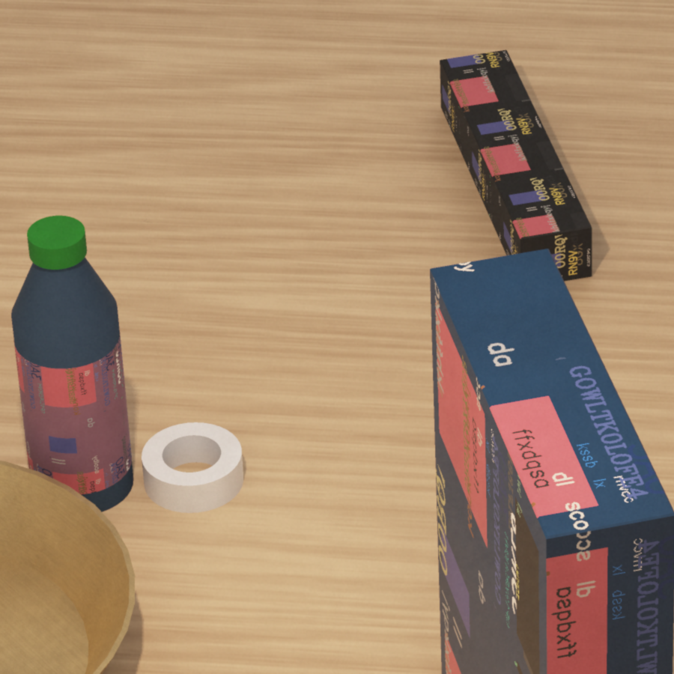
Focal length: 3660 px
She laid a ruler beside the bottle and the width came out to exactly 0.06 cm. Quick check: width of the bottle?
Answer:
That 0.06 cm doesn't fit this picture. I'd estimate 0.06 meters.
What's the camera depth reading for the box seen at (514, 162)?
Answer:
2.17 meters
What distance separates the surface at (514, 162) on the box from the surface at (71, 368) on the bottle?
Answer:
0.37 meters
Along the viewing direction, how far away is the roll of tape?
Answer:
1.96 meters
